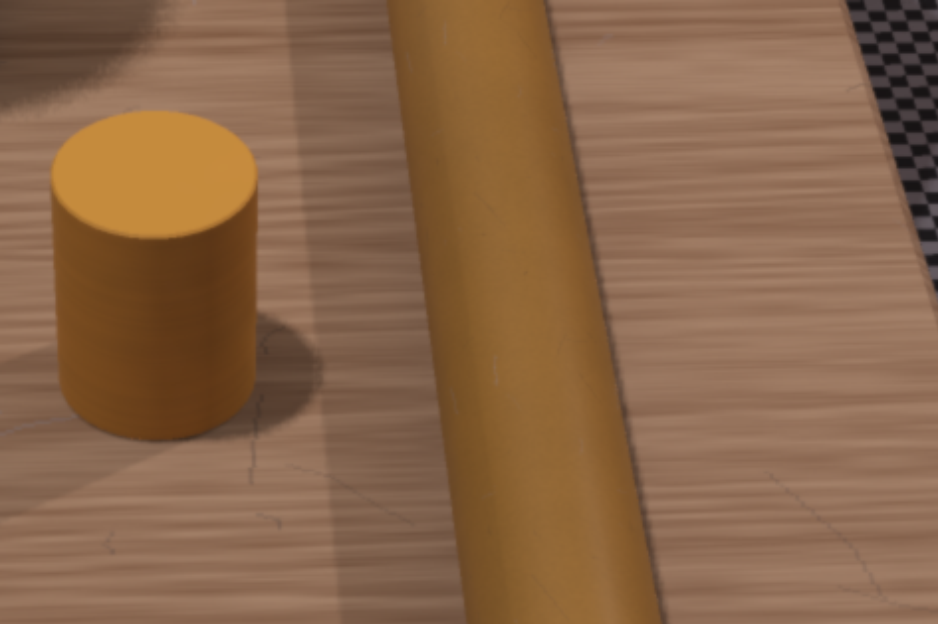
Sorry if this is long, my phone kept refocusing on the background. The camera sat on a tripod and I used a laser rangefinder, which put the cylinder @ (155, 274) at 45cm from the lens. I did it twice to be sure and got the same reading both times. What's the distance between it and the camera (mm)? 450 millimeters
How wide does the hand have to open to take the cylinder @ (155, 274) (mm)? Approximately 28 millimeters
